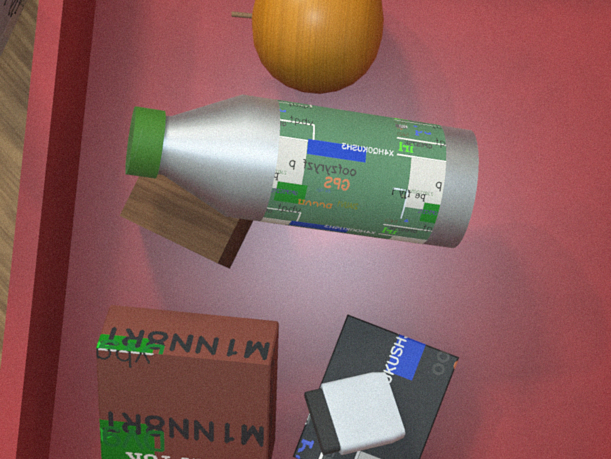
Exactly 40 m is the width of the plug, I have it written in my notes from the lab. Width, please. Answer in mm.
That 40 m doesn't fit this picture. I'd estimate 40mm.

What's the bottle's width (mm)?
54mm

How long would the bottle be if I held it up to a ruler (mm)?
153mm

